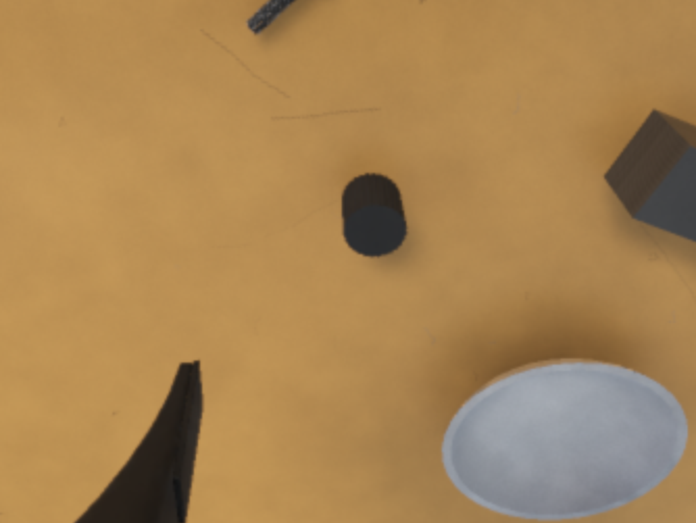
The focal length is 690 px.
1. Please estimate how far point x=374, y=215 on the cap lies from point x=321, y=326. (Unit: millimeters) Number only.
61
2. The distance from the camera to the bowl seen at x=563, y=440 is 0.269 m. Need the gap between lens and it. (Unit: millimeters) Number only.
269
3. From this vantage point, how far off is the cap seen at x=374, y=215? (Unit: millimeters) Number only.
191
